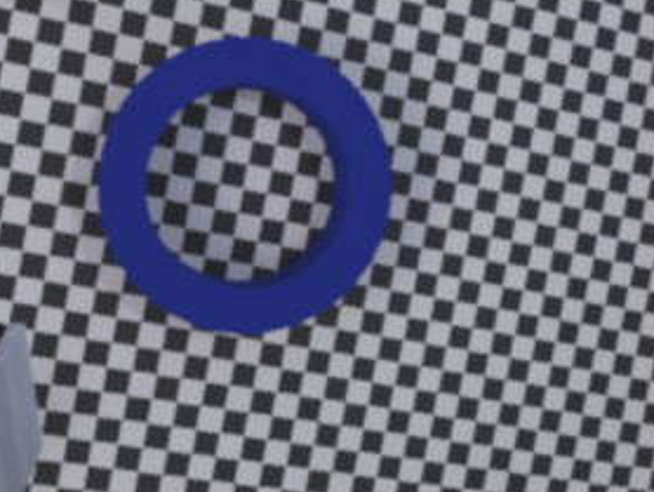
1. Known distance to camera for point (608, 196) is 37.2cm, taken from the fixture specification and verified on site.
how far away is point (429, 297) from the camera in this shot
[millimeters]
357 mm.
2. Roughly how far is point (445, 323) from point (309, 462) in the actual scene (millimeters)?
81 mm.
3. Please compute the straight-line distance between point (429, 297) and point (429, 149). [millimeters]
62 mm.
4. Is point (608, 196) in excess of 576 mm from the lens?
No.
